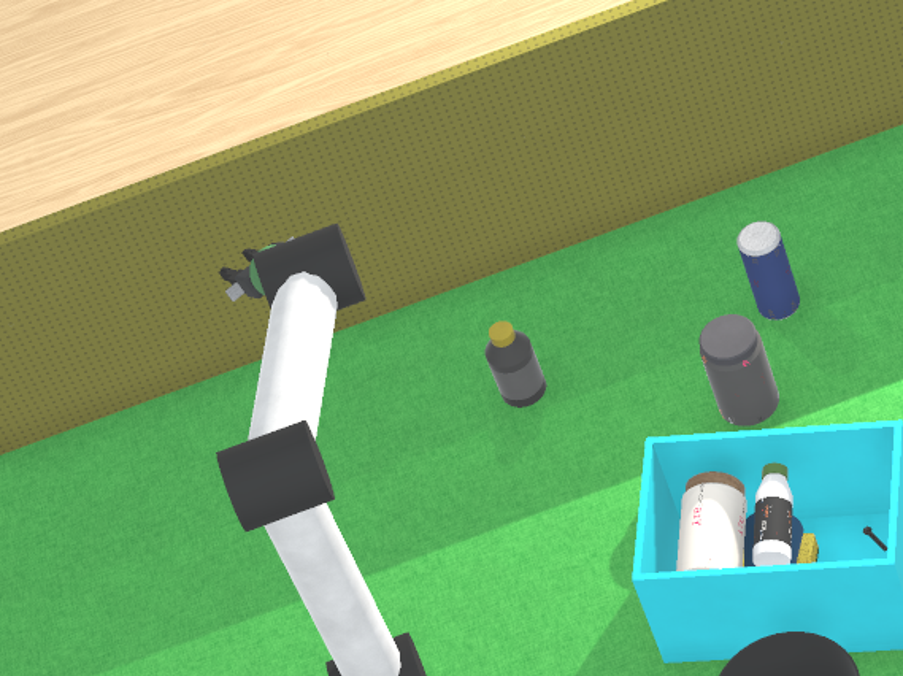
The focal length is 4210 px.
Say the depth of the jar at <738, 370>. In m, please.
~4.96 meters

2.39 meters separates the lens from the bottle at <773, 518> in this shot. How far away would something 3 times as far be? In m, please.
7.17 meters

